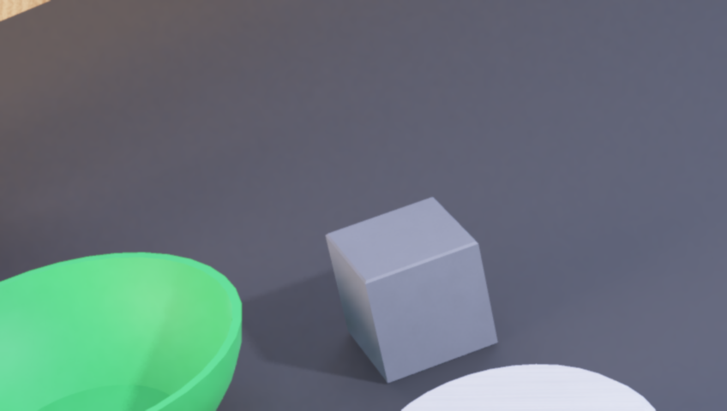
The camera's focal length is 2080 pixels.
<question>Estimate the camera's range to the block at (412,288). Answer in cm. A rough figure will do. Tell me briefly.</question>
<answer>66 centimetres, roughly.</answer>
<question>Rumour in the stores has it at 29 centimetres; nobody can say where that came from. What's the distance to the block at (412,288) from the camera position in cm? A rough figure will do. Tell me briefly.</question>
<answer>It's roughly 66 centimetres from the lens.</answer>
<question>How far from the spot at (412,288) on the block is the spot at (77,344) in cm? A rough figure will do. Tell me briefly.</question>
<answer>Somewhere around 12 centimetres.</answer>
